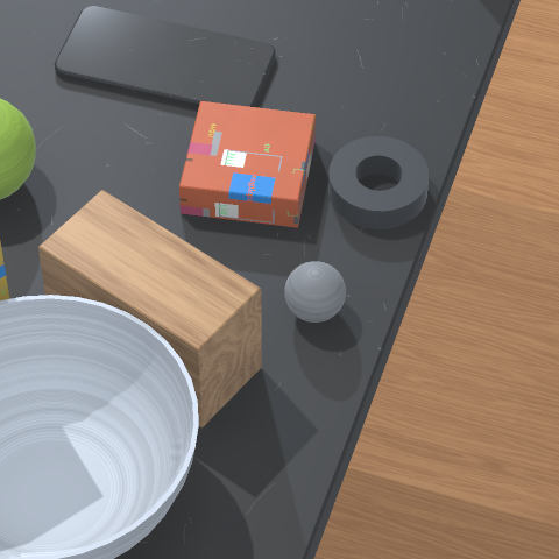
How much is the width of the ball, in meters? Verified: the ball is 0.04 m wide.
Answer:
0.04 m
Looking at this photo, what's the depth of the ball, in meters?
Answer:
1.39 m
